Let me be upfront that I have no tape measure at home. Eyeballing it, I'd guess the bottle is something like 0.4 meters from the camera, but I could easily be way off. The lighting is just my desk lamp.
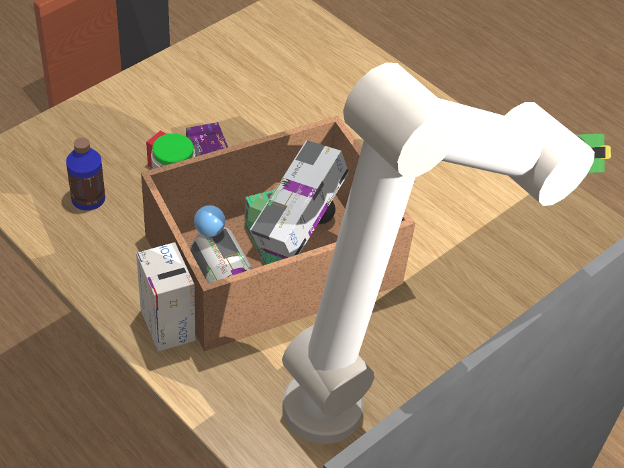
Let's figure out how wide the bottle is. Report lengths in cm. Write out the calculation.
Distance from the camera ≈ 213.8 cm
Endpoints: (67, 176), (102, 171)
Apparent span = √((102 - 67)² + (176 - 171)²) = 35 px
Focal length ≈ 1120 px
True span = distance from the camera × apparent span / focal length = 213.8 × 35 / 1120 = 6.7 cm
